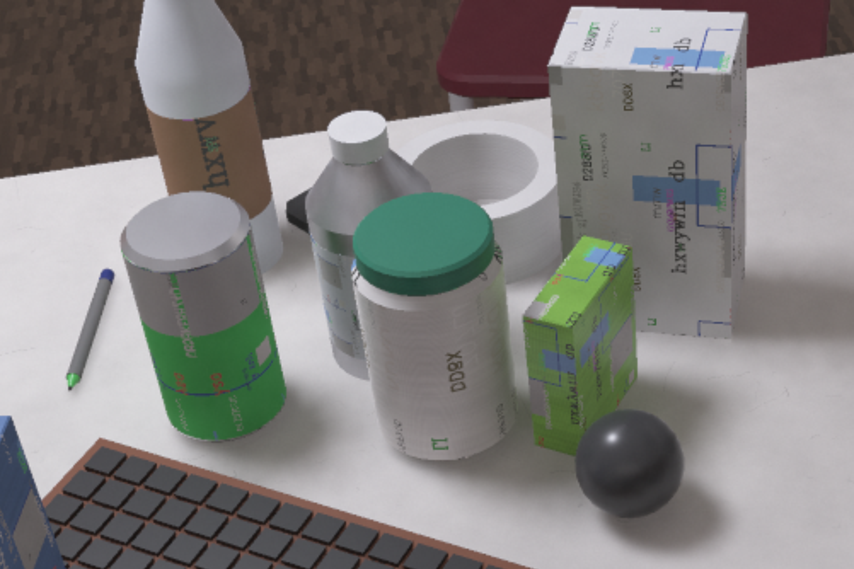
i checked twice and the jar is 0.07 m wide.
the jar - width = 0.07 m
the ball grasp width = 0.05 m
